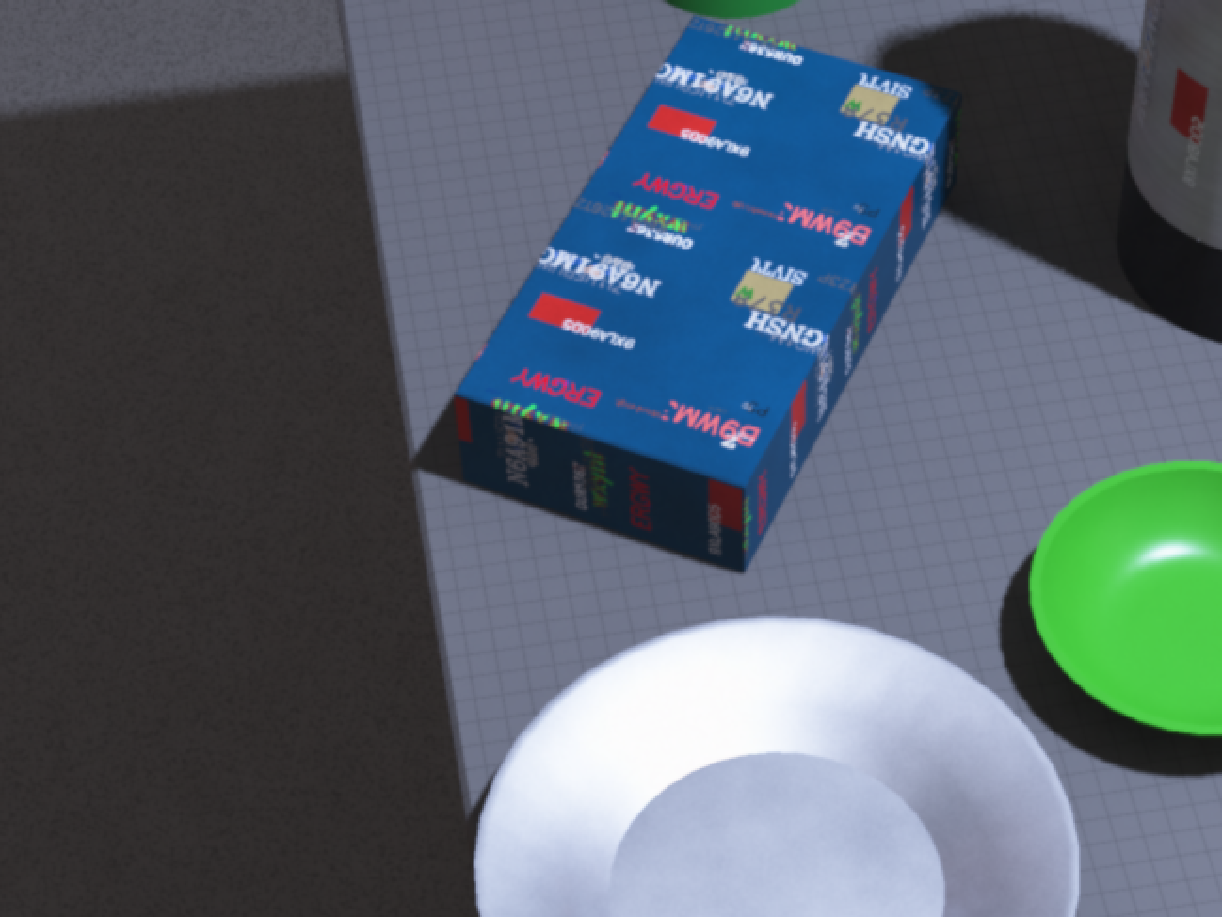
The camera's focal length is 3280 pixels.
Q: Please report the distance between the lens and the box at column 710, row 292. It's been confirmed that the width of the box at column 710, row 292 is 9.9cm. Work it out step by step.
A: True span = 9.9 cm (your figure)
Endpoints: (570, 209), (855, 363)
Span in the image = sqrt((855 - 570)**2 + (363 - 209)**2) = 324 px
Distance from the camera = focal length * true span / span in the image = 3280 * 9.9 / 324 = 100.2 cm
